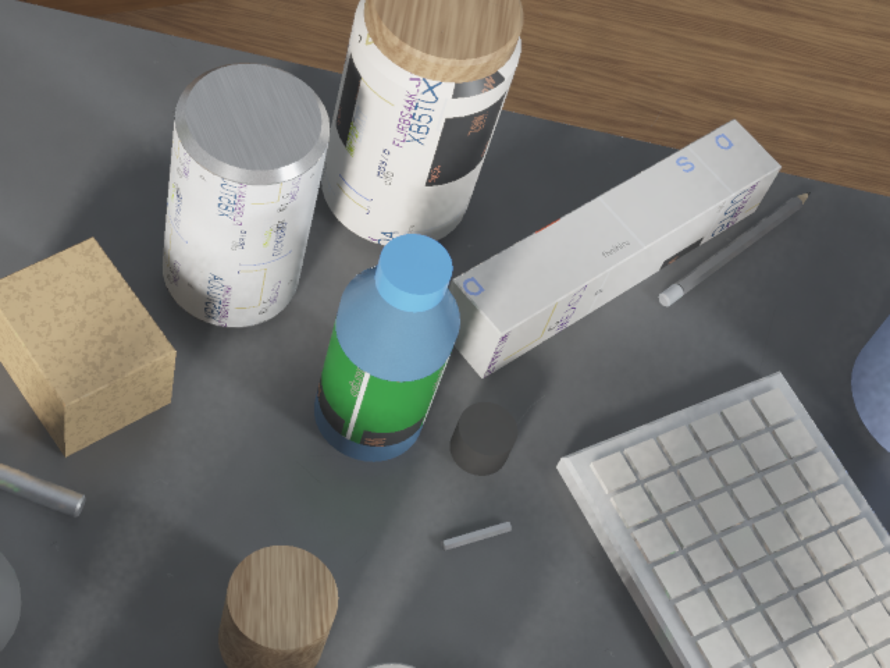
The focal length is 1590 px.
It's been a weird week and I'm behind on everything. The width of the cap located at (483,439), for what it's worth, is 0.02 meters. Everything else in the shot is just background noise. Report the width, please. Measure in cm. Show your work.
True span = 2.0 cm (your figure)
There's nothing to calculate: the width is 2.0 cm.
